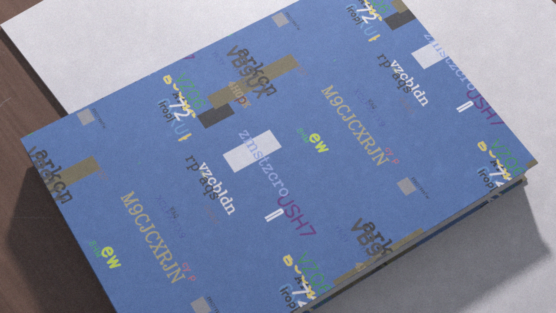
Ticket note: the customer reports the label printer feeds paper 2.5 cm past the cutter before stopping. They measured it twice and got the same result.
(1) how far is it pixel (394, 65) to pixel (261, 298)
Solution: 12 cm.
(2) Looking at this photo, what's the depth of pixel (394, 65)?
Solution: 38 cm.
